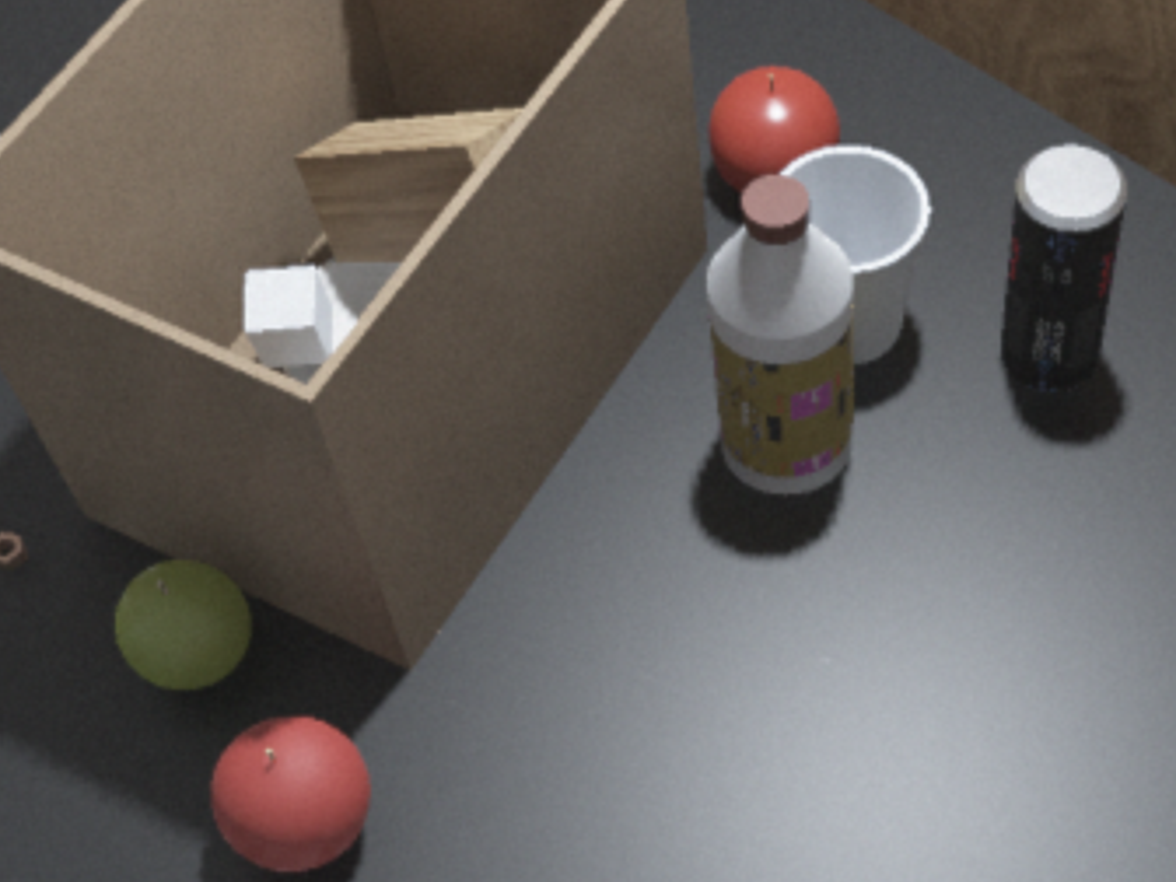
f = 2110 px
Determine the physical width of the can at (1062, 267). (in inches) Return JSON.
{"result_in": 1.9}

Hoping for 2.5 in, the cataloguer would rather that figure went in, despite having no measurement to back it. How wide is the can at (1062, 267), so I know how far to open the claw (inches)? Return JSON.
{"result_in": 1.9}

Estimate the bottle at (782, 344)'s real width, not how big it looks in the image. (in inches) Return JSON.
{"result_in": 2.6}

